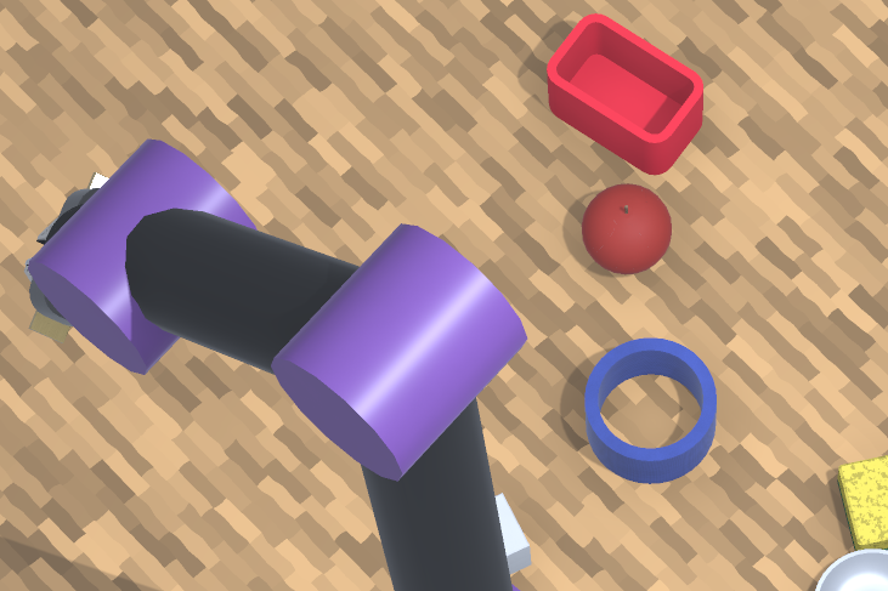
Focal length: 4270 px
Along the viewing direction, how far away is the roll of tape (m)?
3.11
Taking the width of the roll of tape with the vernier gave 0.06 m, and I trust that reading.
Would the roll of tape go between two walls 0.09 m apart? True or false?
True.
